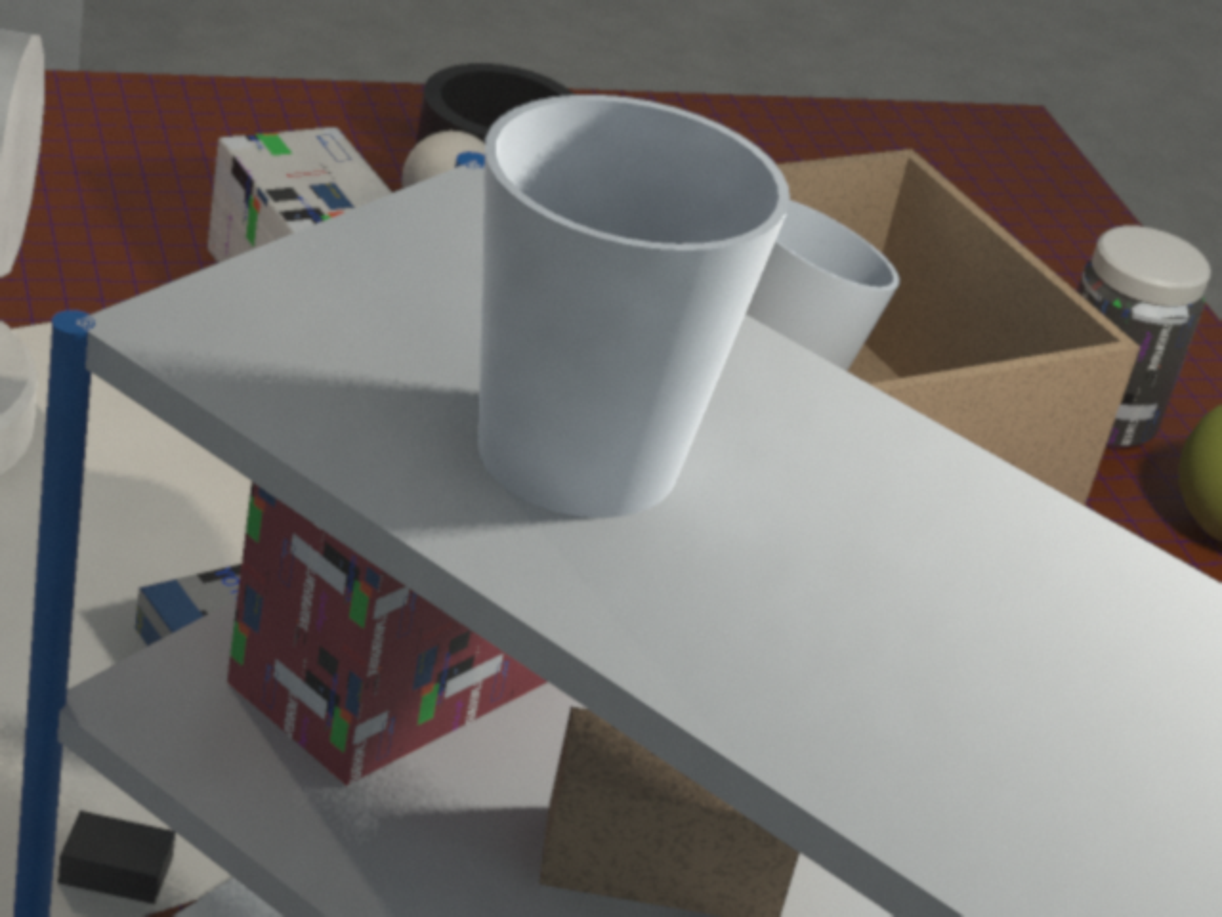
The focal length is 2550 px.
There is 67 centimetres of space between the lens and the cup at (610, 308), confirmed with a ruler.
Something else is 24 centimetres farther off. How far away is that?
91 centimetres
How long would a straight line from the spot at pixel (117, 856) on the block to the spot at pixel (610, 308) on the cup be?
41.8 centimetres
